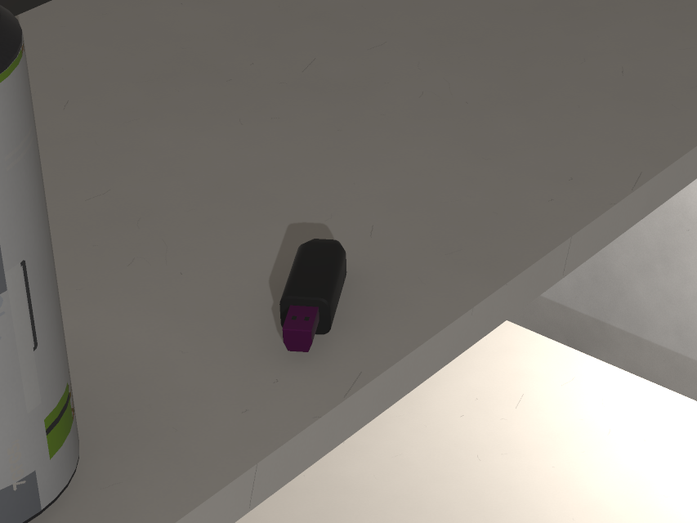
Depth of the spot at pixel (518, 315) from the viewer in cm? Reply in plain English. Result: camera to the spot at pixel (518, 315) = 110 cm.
The scene depth at the spot at pixel (518, 315) is 110 cm.

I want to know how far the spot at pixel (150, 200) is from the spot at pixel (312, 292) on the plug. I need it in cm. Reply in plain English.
The distance from the spot at pixel (312, 292) on the plug to the spot at pixel (150, 200) is 9 cm.

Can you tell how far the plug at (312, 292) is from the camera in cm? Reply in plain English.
The camera sees the plug at (312, 292) at a depth of 47 cm.

